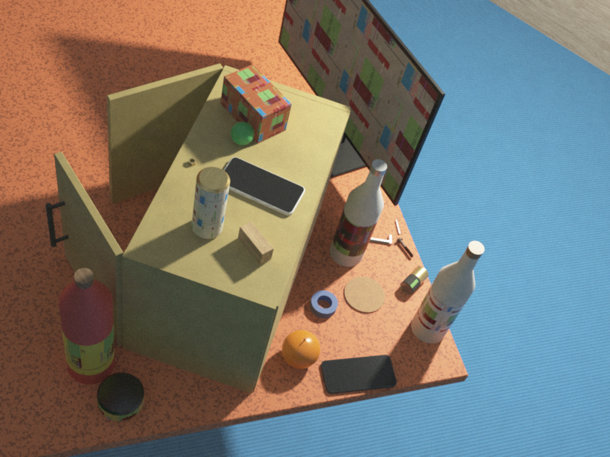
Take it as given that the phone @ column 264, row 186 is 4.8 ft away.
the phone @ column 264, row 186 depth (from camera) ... 4.8 ft
